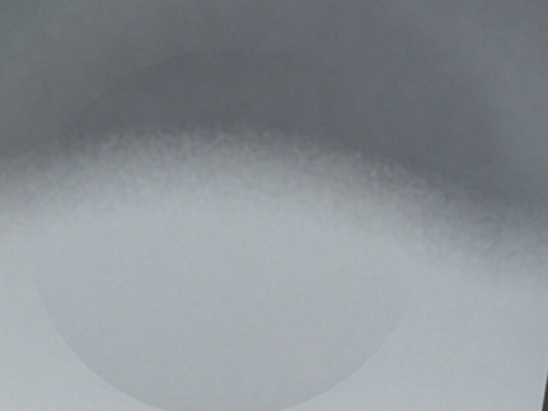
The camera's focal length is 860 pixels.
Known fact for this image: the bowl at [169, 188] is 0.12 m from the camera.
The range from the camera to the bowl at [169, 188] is 0.12 m.
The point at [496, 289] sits 0.13 m from the camera.
